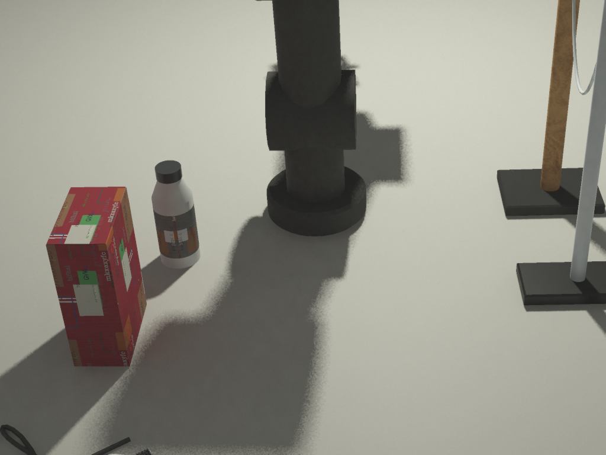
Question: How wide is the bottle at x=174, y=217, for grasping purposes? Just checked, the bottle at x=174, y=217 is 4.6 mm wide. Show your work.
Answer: 4.6 mm can't be right, so I'll go by the picture.
Distance from the camera: about 120.6 cm
Opposite edges: (154, 217), (194, 211)
Span in the image = sqrt((194 - 154)^2 + (217 - 211)^2) = 40 px
Focal length: about 1040 px
Real span = distance from the camera * span in the image / focal length = 120.6 * 40 / 1040 = 4.6 cm
